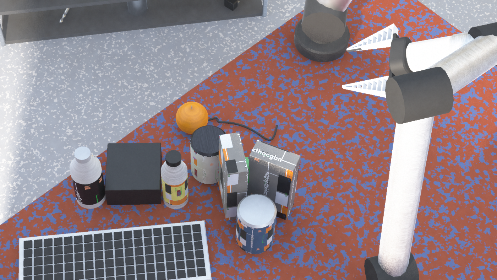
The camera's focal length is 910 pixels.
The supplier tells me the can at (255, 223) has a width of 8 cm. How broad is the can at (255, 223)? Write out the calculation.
Physical size ≈ 8.0 cm (from the question)
Answer: 8.0 cm
